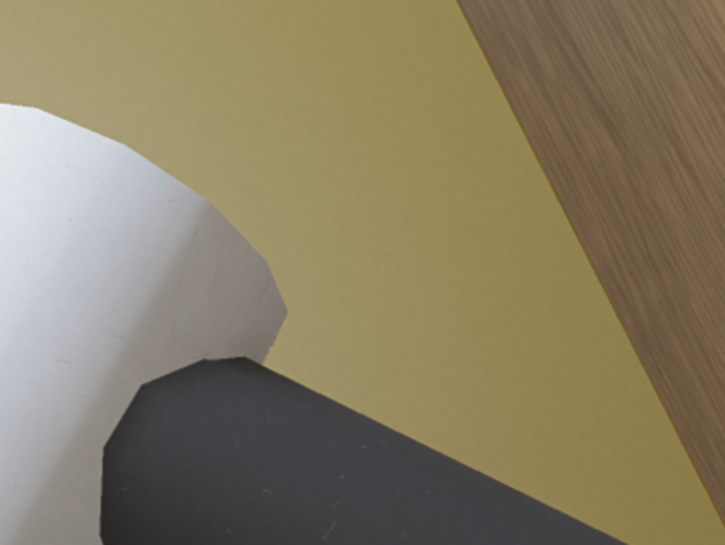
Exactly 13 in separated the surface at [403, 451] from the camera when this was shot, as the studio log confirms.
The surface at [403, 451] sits 13 in from the camera.
